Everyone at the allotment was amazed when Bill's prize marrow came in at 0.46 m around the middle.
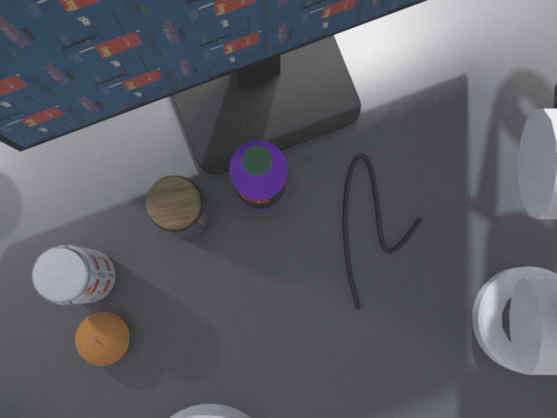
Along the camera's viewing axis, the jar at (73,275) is 0.769 m out.
